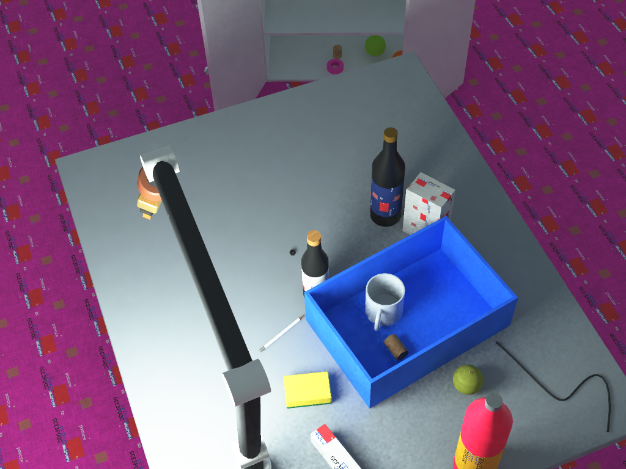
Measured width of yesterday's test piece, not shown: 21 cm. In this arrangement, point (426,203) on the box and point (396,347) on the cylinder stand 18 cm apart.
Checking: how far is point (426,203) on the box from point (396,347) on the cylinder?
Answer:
18 cm
